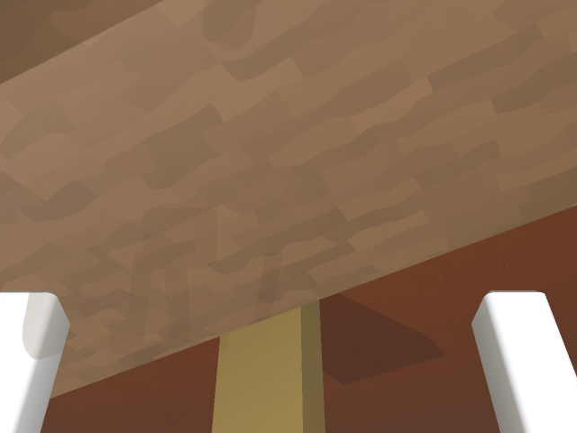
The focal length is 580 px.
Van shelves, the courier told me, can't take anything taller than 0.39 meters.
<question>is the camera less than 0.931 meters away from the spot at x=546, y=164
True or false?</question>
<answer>true</answer>
